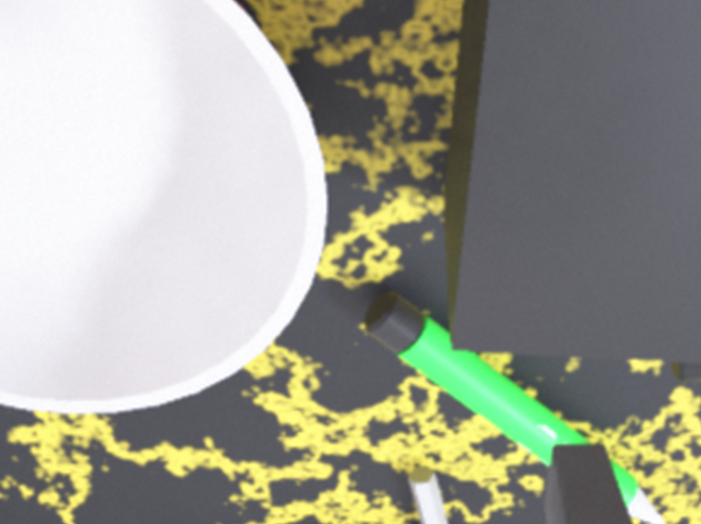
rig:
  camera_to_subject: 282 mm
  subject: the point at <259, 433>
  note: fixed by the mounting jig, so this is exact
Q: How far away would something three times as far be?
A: 846 mm
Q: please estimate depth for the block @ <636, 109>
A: roughly 152 mm
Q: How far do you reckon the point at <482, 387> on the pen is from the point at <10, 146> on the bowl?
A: roughly 136 mm
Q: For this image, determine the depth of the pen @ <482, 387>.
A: roughly 250 mm
